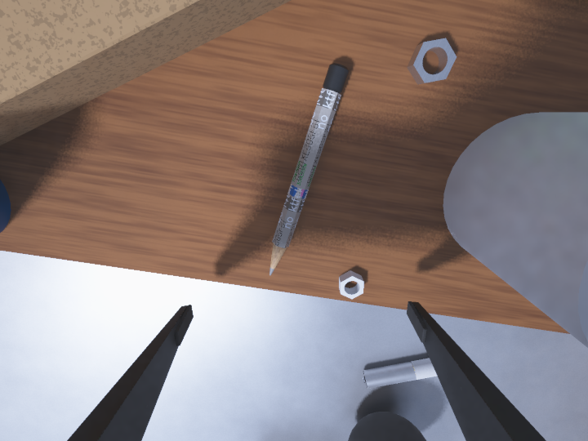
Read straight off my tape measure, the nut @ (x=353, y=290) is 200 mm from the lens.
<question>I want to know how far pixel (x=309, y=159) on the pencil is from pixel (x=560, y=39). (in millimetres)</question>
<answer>140 mm</answer>
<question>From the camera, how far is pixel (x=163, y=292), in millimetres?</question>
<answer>205 mm</answer>
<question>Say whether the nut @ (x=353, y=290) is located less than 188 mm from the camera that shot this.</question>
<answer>no</answer>
